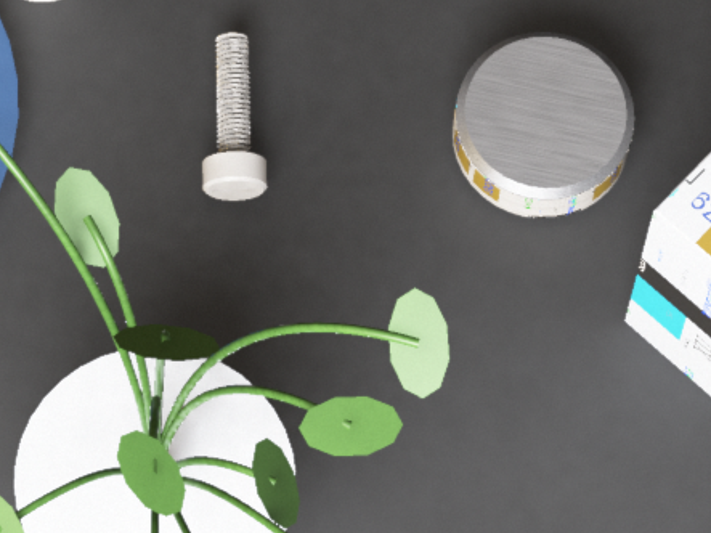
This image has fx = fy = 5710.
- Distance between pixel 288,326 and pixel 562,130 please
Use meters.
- around 0.42 meters
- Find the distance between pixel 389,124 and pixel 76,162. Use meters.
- around 0.15 meters
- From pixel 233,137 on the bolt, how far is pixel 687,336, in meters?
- around 0.24 meters
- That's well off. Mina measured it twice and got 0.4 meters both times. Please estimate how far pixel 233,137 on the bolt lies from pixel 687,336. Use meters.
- 0.4 meters
